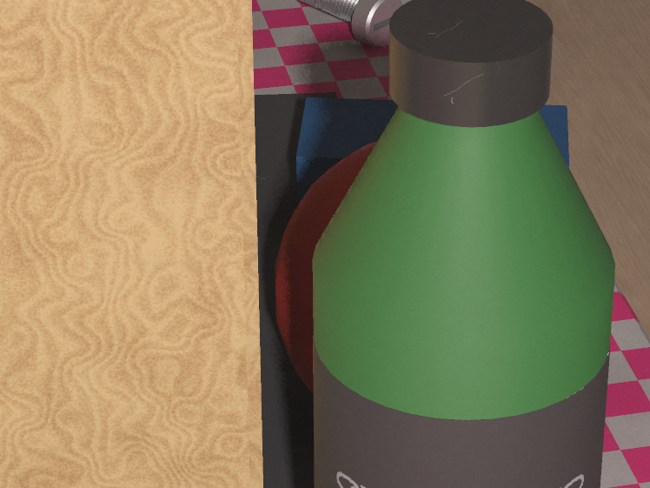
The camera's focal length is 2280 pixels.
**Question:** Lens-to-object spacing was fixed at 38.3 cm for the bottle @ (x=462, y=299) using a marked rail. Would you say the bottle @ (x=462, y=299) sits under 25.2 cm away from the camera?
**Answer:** no

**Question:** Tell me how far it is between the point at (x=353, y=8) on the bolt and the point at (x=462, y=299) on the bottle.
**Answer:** 34.1 cm

